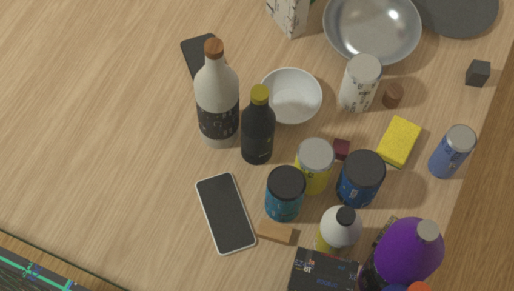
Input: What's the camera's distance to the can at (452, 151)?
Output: Depth: 1149mm.
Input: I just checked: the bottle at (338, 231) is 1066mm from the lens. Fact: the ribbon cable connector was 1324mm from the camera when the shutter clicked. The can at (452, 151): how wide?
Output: 51mm wide.
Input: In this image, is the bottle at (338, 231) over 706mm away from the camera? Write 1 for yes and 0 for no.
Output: 1
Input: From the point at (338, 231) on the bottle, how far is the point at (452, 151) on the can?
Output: 254mm
